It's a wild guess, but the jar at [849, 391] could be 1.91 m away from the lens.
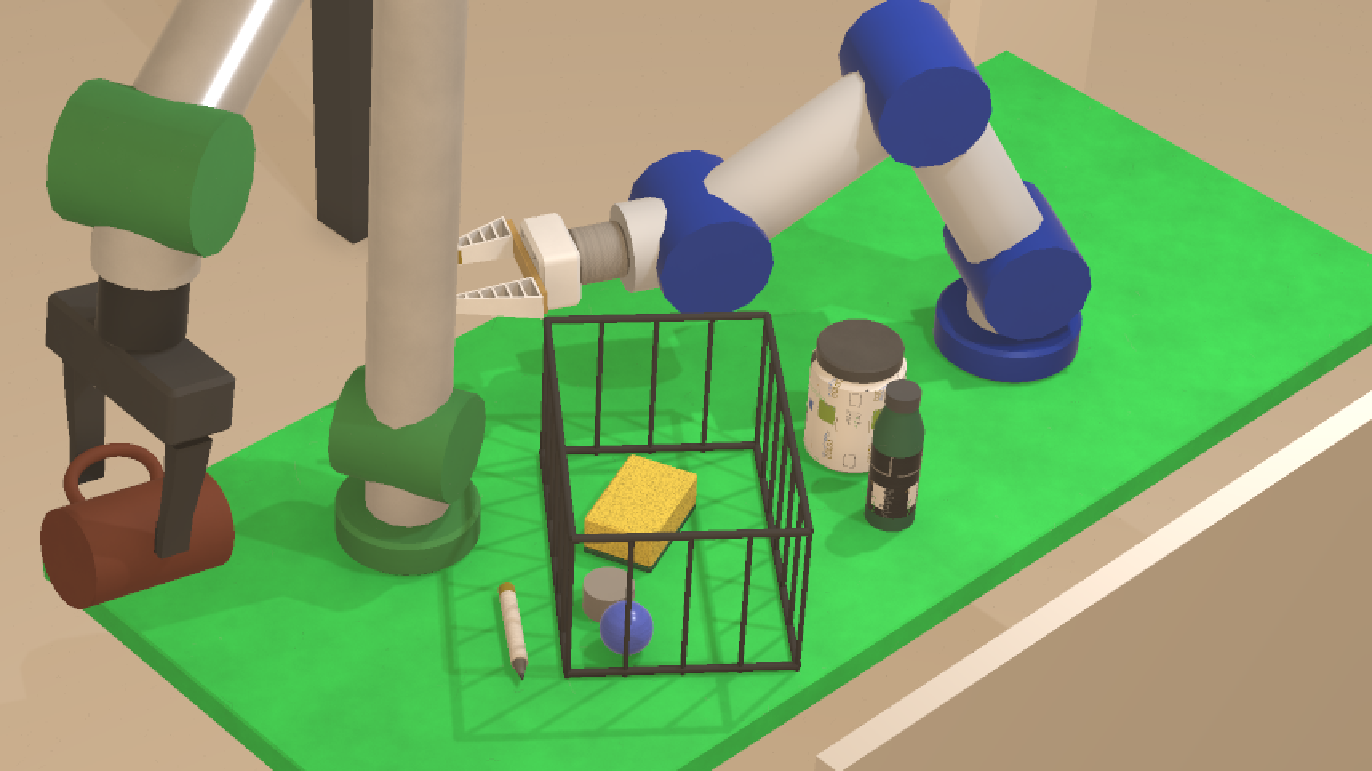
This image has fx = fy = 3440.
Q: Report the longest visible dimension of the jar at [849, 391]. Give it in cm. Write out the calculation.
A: Distance ≈ 296.8 cm
Edges: (825, 465), (872, 322)
Size in pixels = √((872 − 825)² + (465 − 322)²) = 151 px
Real size = distance × size in pixels / focal length = 296.8 × 151 / 3440 = 13.0 cm
